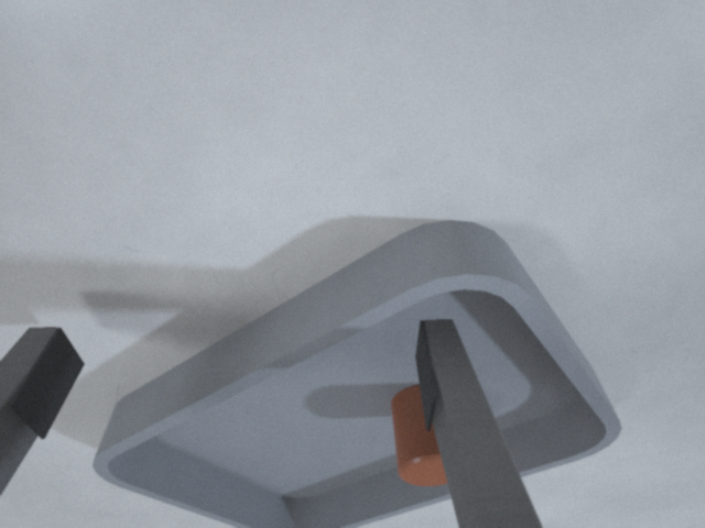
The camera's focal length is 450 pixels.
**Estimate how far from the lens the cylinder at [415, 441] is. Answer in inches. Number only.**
6.7

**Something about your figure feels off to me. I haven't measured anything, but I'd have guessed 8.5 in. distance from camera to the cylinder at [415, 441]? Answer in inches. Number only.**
6.7

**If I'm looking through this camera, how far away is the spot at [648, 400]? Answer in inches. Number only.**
8.2

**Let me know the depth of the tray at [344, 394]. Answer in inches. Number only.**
7.5

